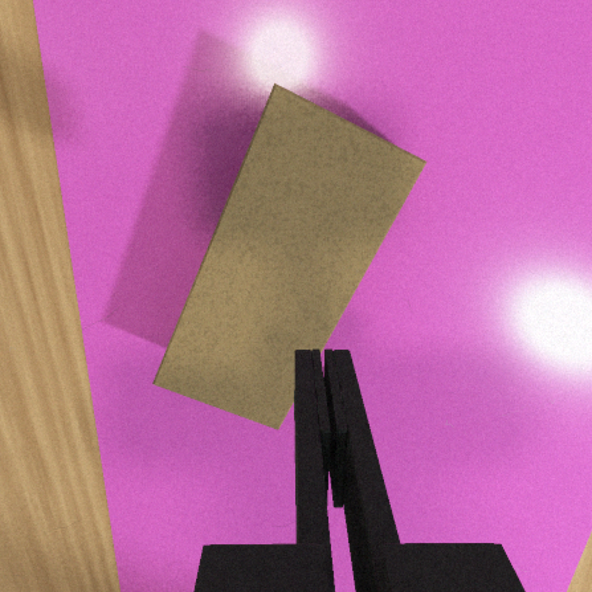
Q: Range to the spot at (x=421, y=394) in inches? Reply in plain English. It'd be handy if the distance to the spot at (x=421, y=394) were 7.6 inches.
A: Its depth is about 8.5 inches.
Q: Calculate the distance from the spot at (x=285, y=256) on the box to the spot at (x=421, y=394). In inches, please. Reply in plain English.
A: Roughly 4.1 inches in a straight line.
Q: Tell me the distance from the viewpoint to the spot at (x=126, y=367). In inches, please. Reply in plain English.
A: The depth is 8.2 inches.
